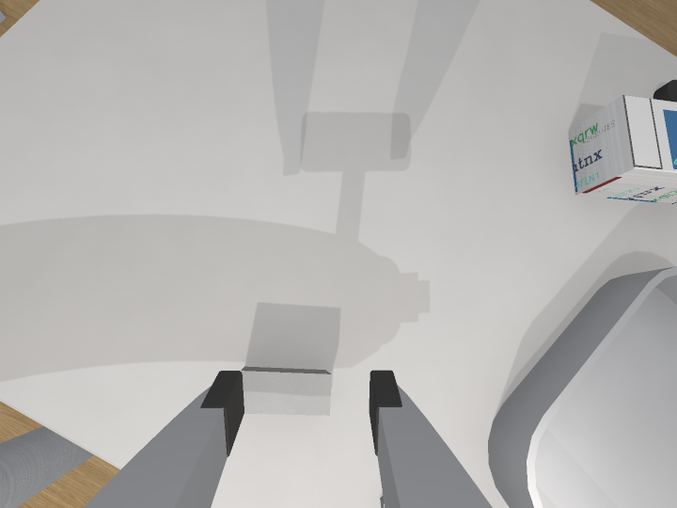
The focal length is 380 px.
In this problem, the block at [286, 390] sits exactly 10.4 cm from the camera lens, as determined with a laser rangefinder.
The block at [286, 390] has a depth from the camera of 10.4 cm.
